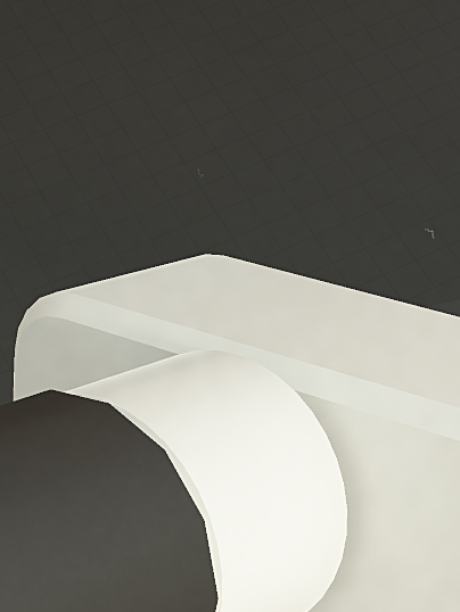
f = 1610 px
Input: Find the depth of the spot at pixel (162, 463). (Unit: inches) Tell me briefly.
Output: The depth of the spot at pixel (162, 463) is 9.1 inches.
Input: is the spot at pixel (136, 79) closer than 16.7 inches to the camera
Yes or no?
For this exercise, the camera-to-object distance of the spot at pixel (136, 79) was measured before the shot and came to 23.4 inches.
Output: No.
